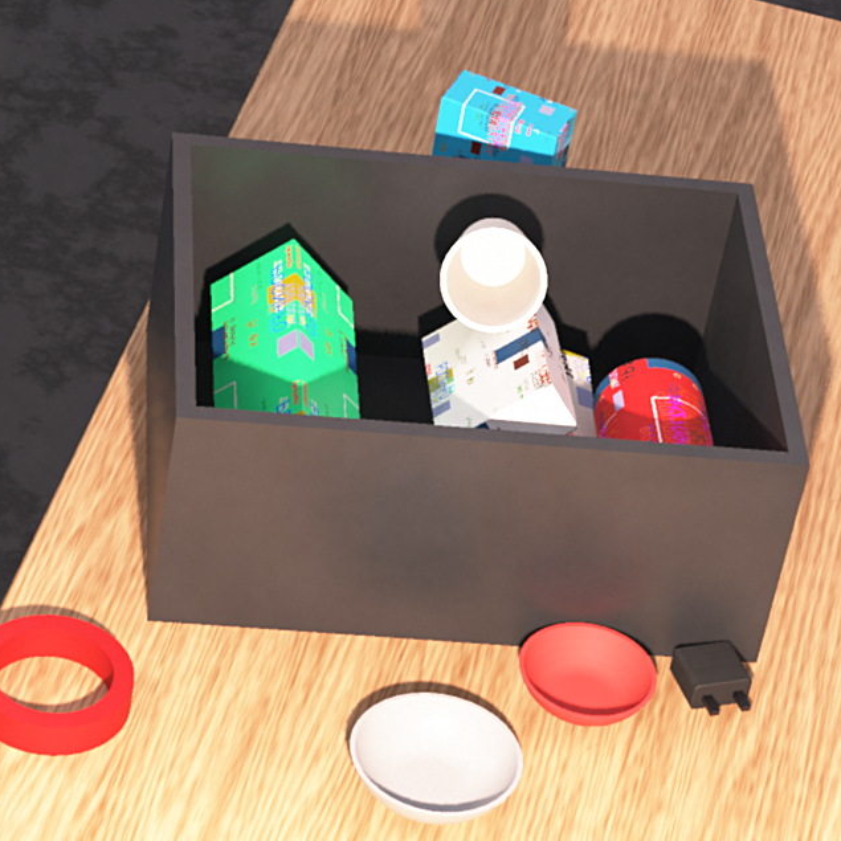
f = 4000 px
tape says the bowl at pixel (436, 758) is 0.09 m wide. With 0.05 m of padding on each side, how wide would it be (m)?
That comes to 0.19 m.
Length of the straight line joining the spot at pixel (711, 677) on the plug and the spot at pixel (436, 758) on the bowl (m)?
Straight line: 0.17 m.
